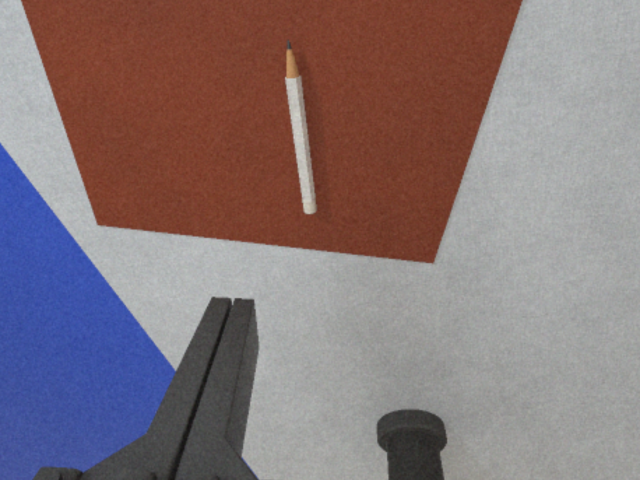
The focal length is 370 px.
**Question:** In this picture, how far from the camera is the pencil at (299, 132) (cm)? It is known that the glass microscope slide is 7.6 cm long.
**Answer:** 25.6

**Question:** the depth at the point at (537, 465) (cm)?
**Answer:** 52.6

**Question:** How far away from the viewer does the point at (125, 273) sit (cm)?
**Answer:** 36.9

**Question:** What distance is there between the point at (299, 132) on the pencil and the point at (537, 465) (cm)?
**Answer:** 58.4

